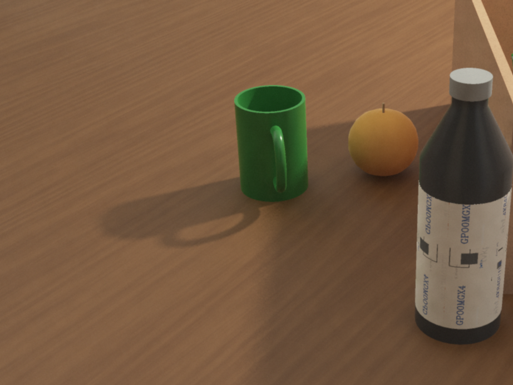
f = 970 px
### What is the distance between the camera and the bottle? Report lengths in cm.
around 69.5 cm

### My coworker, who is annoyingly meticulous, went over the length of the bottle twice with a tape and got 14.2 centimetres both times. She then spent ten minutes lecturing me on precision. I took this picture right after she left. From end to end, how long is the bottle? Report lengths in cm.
14.2 cm

